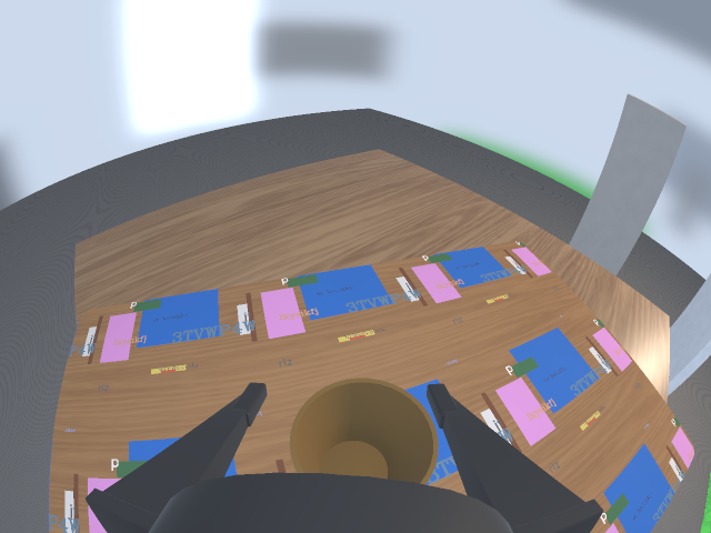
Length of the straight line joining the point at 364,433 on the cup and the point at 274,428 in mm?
approx. 72 millimetres
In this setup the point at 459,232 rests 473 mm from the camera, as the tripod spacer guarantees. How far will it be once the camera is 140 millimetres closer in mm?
333 millimetres
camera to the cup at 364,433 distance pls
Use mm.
approx. 206 millimetres
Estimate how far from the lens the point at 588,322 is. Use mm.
approx. 334 millimetres
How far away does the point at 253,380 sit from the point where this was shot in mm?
approx. 250 millimetres
